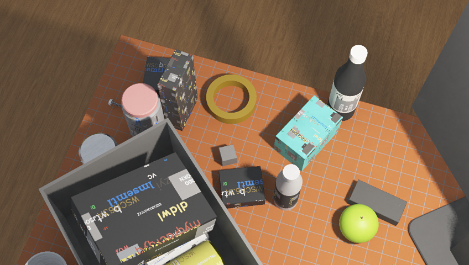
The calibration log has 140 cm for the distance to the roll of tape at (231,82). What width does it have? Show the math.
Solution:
Depth = 140.0 cm, as given
Opposite edges: (206, 99), (256, 99)
Size in pixels = 256 - 206 = 50 px
Focal length ≈ 670 px
Real size = depth × size in pixels / focal length = 140.0 × 50 / 670 = 10.4 cm
